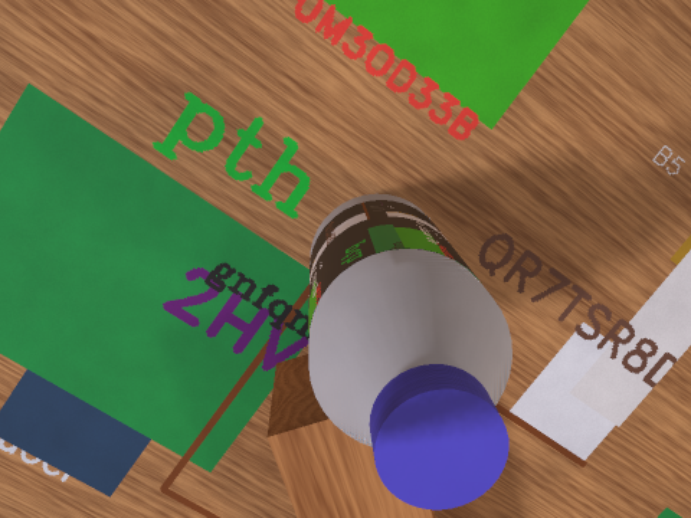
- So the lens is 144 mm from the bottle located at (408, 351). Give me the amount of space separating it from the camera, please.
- 144 mm
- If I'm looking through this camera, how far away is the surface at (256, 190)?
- 252 mm
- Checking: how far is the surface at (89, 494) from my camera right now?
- 283 mm
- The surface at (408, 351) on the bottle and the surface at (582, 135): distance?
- 148 mm
